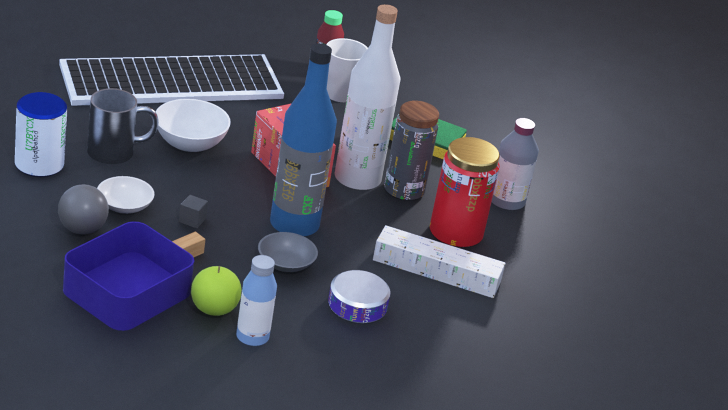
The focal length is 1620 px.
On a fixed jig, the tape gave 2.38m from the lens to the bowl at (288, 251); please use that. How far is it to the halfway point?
1.19m.
